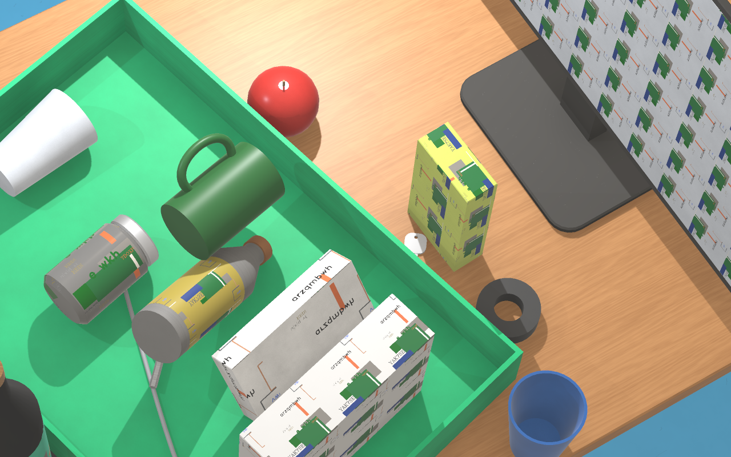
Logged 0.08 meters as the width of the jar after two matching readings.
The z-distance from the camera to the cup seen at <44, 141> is 2.85 meters.
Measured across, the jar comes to 0.08 meters.
